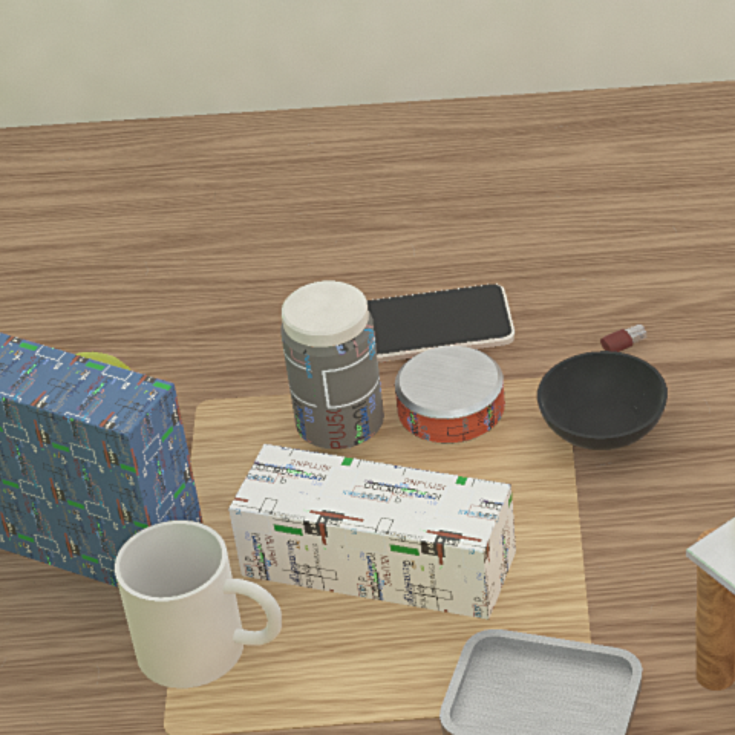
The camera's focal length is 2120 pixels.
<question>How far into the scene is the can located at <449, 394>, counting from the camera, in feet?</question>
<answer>5.4 feet or so.</answer>
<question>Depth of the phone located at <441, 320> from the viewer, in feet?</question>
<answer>The phone located at <441, 320> sits about 5.8 feet away.</answer>
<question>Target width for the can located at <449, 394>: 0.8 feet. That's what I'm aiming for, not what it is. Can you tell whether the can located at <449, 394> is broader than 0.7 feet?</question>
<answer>No.</answer>
